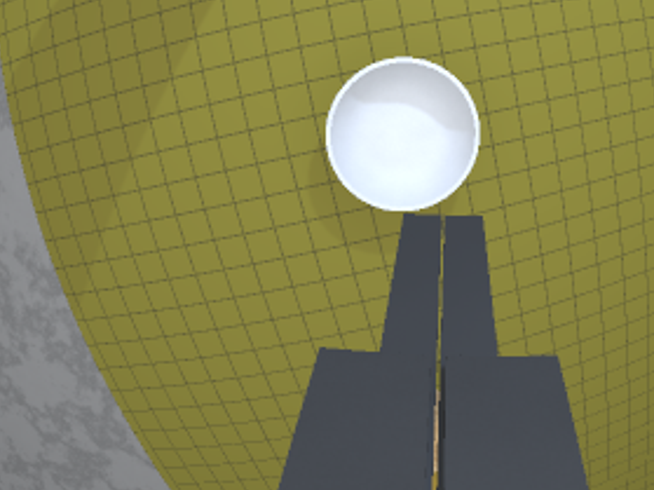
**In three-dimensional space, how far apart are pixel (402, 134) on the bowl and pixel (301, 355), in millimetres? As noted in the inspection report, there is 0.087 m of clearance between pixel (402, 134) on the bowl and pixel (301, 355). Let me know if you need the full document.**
87 millimeters

